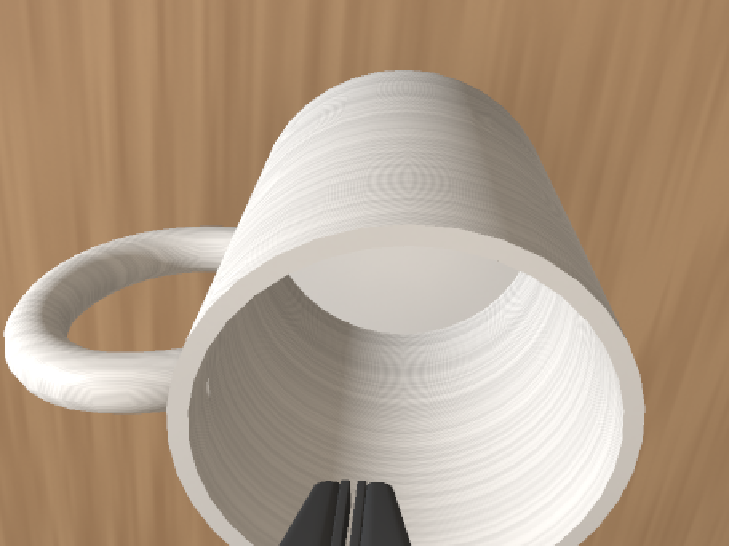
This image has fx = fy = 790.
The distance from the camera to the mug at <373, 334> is 198 millimetres.
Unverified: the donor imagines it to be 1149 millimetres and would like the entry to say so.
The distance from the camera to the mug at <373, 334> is 198 millimetres.
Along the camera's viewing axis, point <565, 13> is 166 millimetres out.
